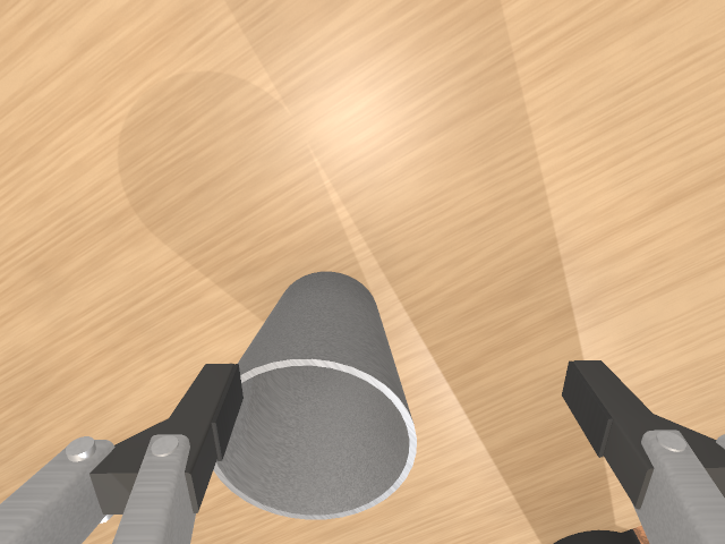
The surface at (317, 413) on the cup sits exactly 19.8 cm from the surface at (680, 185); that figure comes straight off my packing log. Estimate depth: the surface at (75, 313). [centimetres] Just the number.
24.8
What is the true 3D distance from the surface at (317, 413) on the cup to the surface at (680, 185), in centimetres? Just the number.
19.8
